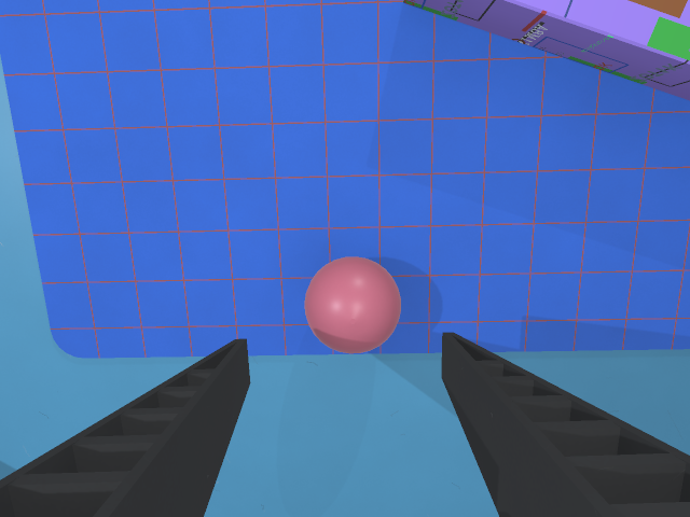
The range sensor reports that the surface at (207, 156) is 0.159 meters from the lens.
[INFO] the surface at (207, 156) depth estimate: 0.159 meters.
